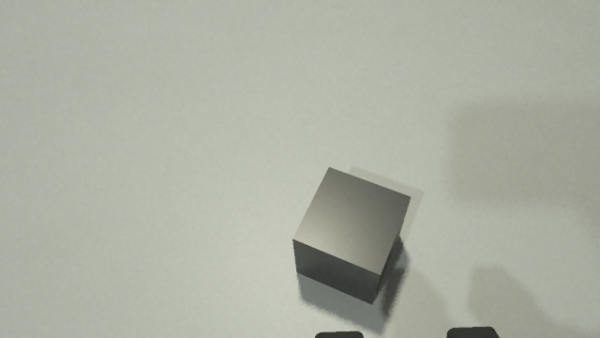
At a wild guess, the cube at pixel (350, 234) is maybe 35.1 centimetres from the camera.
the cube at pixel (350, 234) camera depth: 16.8 centimetres
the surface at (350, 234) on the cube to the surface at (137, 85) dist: 14.4 centimetres
